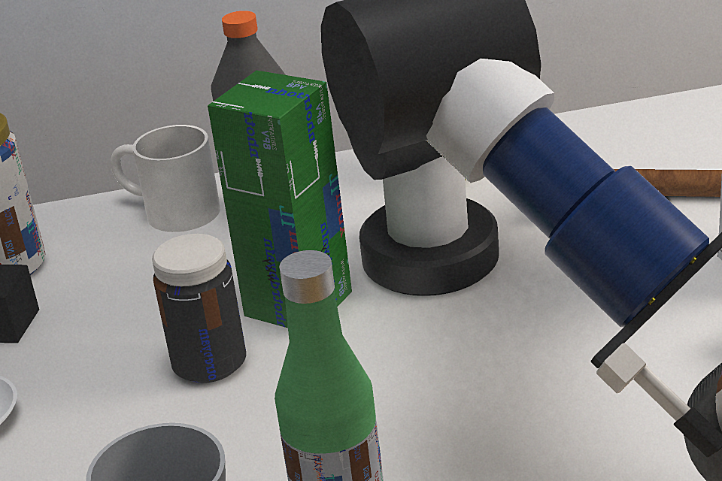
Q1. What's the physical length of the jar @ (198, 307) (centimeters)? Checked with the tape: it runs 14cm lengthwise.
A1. 14

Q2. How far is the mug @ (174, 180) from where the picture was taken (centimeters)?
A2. 146.8

